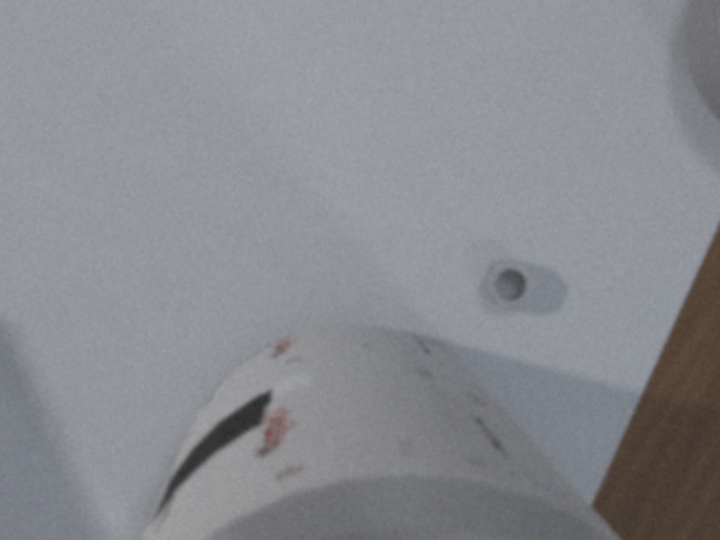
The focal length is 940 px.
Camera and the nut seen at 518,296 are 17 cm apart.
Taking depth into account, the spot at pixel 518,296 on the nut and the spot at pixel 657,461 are 4.2 cm apart.
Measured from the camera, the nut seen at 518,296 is 17 cm away.
